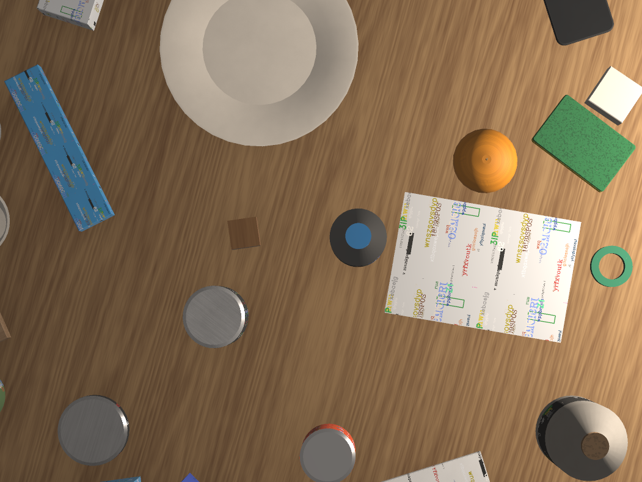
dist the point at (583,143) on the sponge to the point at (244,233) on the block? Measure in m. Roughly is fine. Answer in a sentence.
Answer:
My estimate is 0.4 m.
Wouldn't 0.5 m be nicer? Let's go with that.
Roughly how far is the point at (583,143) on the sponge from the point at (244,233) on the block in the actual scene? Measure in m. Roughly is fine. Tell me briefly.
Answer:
Around 0.4 m.
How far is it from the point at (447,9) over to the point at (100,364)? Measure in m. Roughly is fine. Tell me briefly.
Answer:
0.6 m
